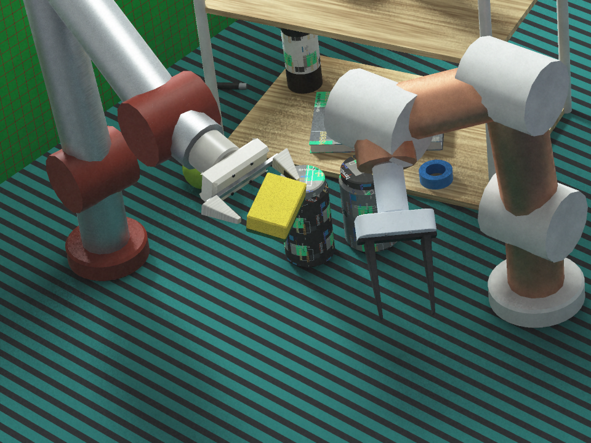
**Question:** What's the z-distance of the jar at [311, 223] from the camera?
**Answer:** 12.3 ft

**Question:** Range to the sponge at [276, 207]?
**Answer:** 10.9 ft

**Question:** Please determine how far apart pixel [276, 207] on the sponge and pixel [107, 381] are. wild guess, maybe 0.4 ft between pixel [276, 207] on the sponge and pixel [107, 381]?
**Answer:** 1.6 ft

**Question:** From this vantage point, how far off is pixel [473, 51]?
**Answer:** 11.2 ft

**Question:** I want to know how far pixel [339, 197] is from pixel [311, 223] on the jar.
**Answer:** 0.7 ft

